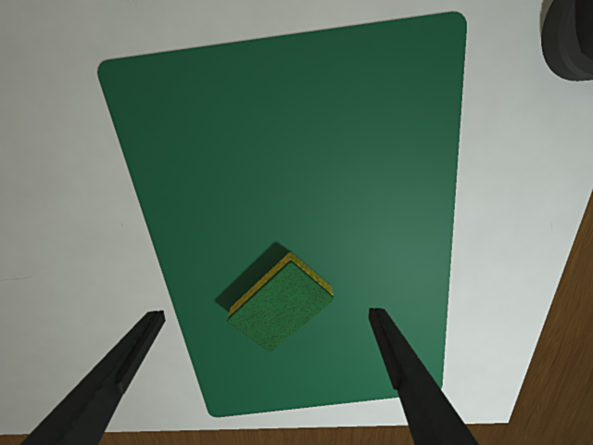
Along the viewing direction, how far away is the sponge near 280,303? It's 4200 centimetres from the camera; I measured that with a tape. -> Roughly 32.7 centimetres. The 4200 centimetres figure must have the wrong number or unit.
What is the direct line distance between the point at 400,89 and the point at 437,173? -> 9.1 centimetres
